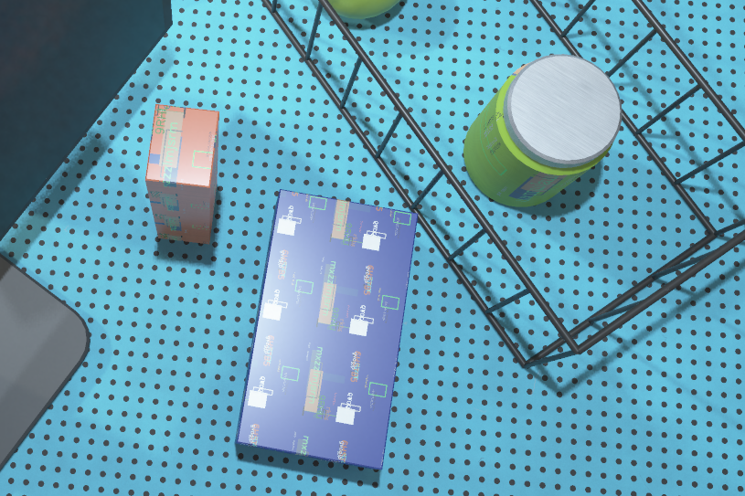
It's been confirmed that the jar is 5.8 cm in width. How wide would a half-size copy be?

Going by the figure you gave, it's 2.9 cm.

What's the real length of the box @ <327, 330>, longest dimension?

13.1 cm end to end.

